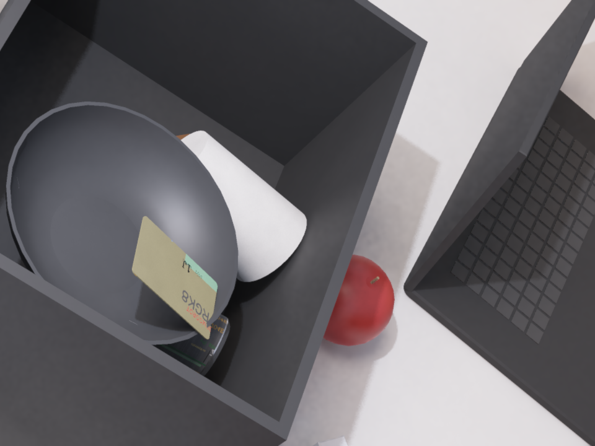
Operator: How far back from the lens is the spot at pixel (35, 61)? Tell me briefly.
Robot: Estimated at 1329 millimetres.
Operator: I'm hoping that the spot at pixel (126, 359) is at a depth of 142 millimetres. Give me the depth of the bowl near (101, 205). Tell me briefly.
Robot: Its depth is about 1148 millimetres.
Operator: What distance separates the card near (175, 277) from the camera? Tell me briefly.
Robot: Somewhere near 1091 millimetres.
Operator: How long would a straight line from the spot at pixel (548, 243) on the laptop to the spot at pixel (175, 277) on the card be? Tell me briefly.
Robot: Looks like 563 millimetres.
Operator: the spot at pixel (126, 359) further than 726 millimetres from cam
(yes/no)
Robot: Yes.
